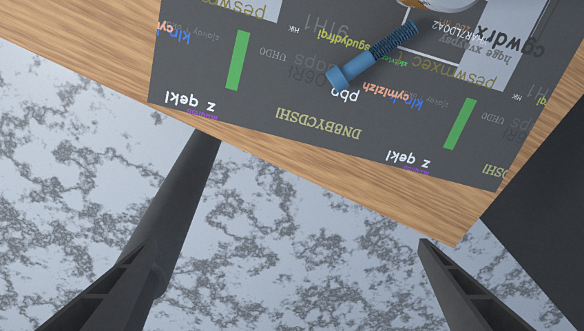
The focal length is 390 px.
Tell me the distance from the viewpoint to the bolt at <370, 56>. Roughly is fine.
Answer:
Around 47 centimetres.
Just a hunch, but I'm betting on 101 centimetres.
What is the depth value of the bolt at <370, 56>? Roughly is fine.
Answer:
Around 47 centimetres.
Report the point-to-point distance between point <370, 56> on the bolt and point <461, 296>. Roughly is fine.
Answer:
Around 40 centimetres.
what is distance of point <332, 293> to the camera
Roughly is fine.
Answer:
Around 163 centimetres.
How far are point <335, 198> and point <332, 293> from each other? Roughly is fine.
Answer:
Around 46 centimetres.
